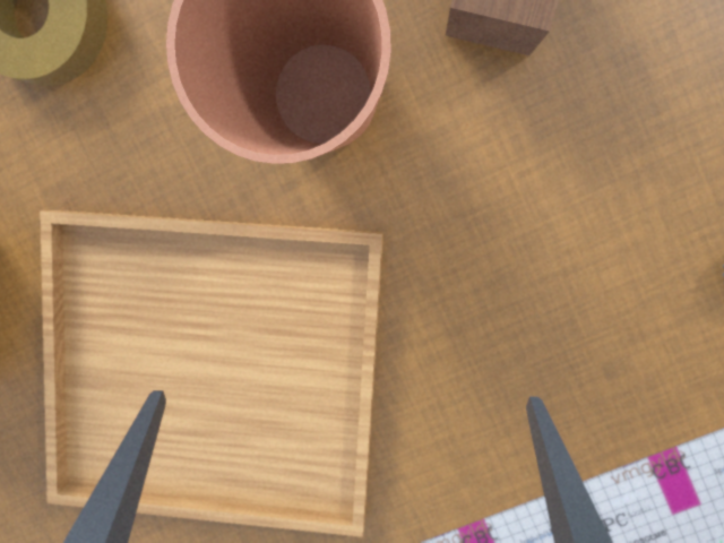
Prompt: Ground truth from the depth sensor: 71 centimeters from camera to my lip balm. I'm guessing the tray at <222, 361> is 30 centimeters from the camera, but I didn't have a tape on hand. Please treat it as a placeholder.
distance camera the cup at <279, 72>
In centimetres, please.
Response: It's 28.9 centimeters away.

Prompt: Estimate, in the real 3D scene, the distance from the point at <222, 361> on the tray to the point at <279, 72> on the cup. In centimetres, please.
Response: Close to 15.8 centimeters.

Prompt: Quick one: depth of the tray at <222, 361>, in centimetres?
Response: Looks like 31.6 centimeters.

